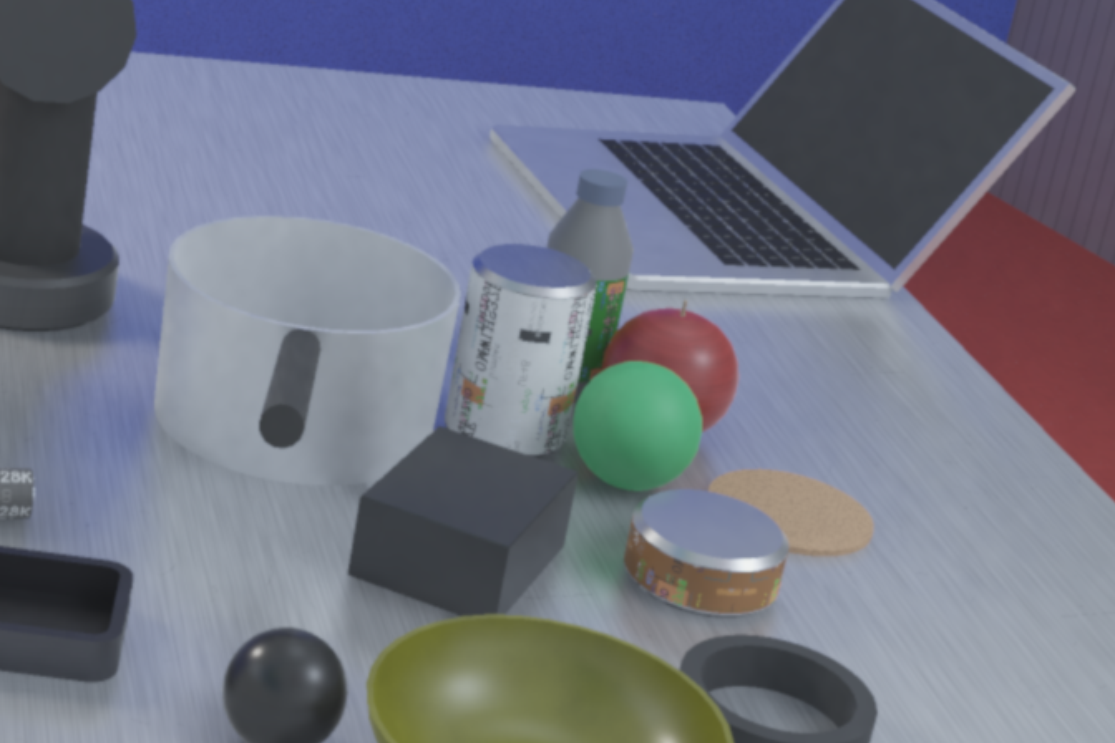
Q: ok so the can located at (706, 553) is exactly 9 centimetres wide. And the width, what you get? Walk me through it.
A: Physical span = 9.0 cm (from the question)
There's nothing to calculate: the width is 9.0 cm.
